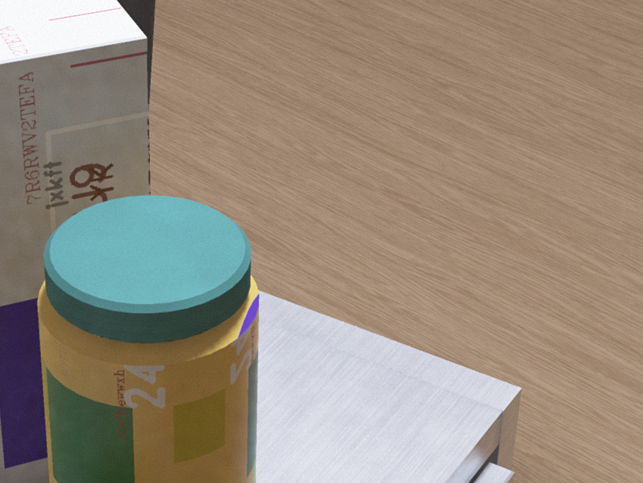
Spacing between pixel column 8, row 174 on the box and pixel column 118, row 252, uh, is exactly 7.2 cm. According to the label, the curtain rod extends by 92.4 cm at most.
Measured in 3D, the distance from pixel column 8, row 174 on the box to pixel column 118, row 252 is 7.2 cm.
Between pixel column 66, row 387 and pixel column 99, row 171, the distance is 10.3 cm.
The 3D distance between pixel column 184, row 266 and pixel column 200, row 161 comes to 376.2 cm.
